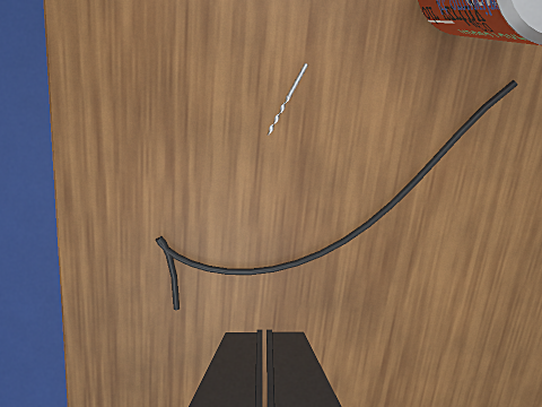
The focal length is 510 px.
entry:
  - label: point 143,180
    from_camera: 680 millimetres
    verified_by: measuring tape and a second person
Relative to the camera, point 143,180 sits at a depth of 680 millimetres.
